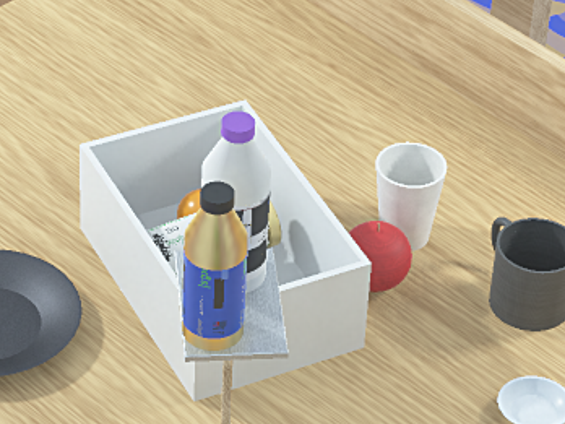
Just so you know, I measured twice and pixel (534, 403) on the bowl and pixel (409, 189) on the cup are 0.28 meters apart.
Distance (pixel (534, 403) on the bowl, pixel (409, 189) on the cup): 0.28 meters
